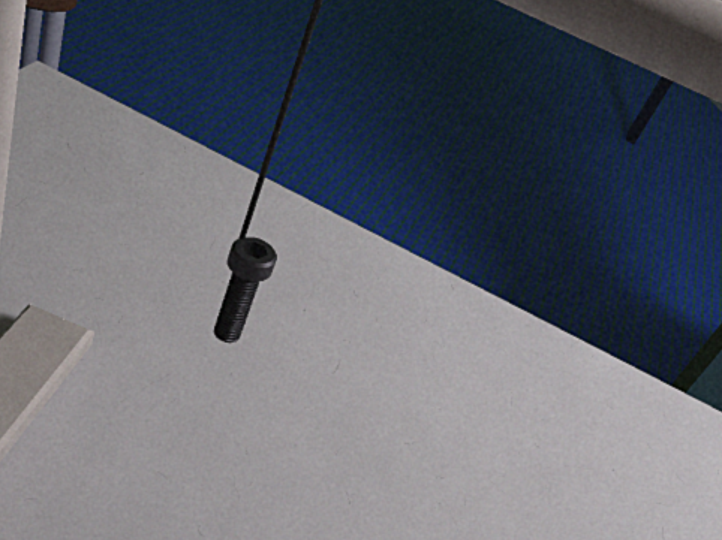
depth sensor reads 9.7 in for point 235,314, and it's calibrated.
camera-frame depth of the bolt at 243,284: 9.4 in.
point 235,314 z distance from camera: 9.7 in.
